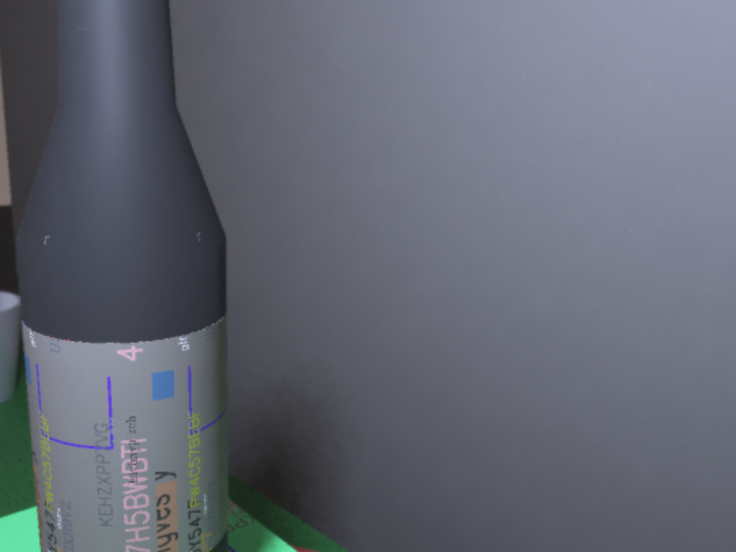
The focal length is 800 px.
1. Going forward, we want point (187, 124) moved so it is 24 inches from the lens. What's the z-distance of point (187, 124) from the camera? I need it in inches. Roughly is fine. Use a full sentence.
The camera is separated from point (187, 124) by 25 inches.
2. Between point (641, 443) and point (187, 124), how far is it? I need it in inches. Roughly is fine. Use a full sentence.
Taking depth into account, point (187, 124) and point (641, 443) are 17 inches apart.
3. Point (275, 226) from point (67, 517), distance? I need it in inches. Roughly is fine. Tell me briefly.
Straight-line distance, point (275, 226) to point (67, 517): 14 inches.
